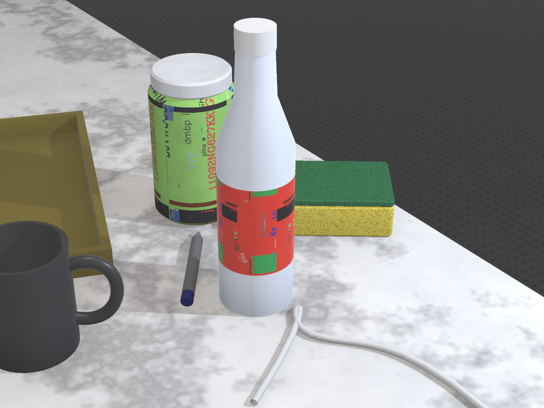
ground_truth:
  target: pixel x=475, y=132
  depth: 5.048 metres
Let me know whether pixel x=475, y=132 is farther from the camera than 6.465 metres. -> No.
